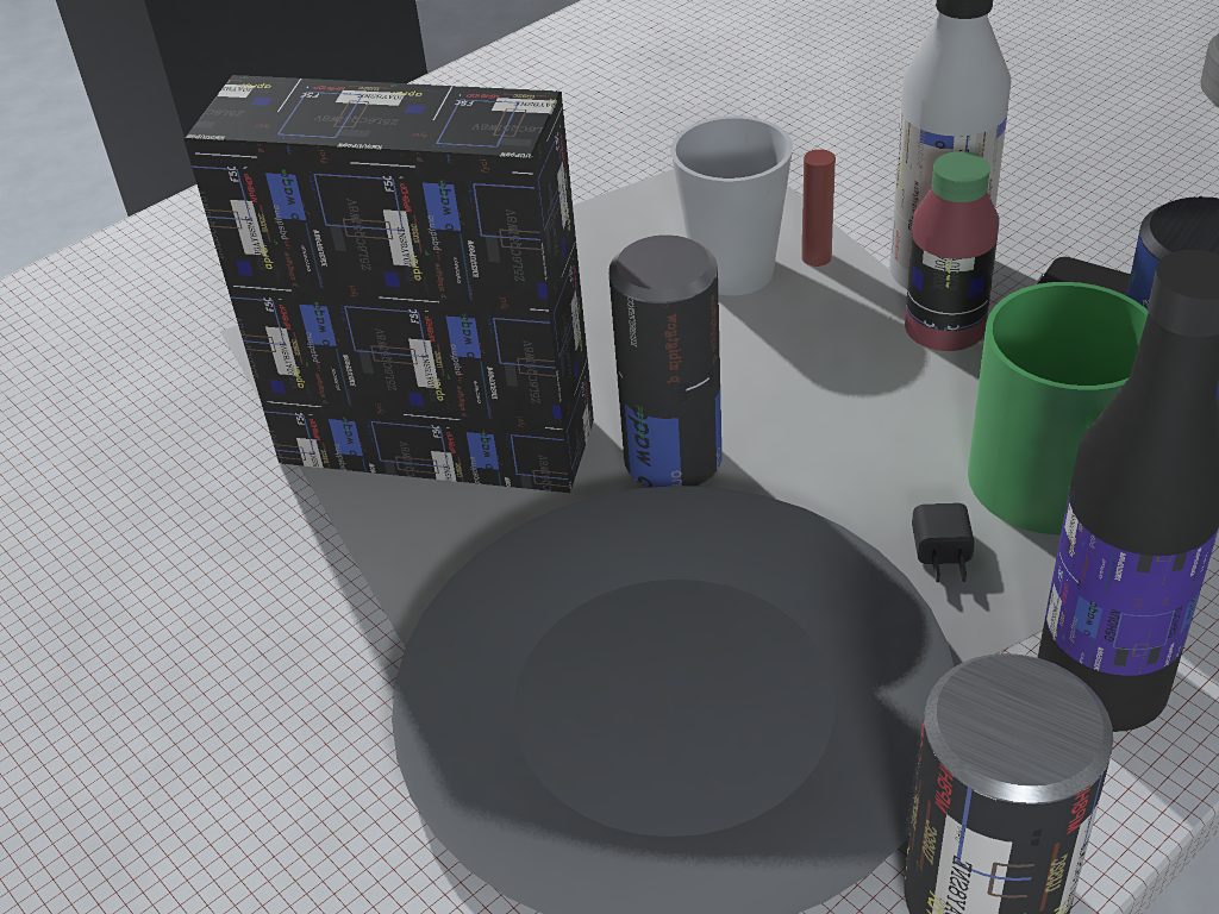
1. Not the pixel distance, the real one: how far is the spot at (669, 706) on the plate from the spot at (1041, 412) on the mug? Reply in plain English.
As the crow flies, the spot at (669, 706) on the plate to the spot at (1041, 412) on the mug is 224 mm.
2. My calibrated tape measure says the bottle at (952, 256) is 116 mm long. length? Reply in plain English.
The true length of the bottle at (952, 256), not its pixel size, is 116 mm.
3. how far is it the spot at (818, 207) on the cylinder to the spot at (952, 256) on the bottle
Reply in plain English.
Between the spot at (818, 207) on the cylinder and the spot at (952, 256) on the bottle, the distance is 112 mm.
